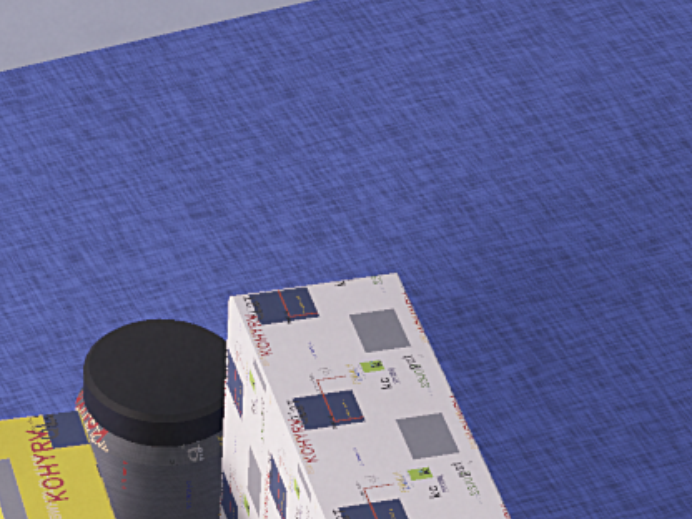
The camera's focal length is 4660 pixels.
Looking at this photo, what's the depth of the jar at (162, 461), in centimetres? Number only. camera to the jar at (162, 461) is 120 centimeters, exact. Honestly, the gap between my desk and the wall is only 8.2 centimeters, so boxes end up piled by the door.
120

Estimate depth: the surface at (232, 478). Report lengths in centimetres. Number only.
114

